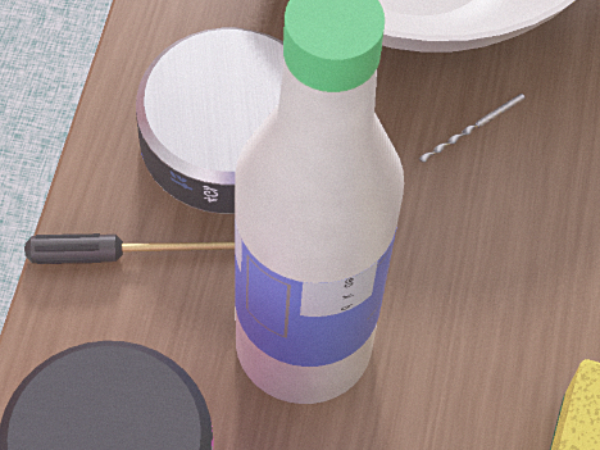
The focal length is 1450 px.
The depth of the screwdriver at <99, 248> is 638 millimetres.
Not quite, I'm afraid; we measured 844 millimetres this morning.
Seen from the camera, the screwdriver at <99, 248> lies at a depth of 844 millimetres.
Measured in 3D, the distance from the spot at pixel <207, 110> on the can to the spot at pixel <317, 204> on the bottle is 233 millimetres.
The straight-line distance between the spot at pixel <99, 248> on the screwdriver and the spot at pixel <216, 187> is 77 millimetres.
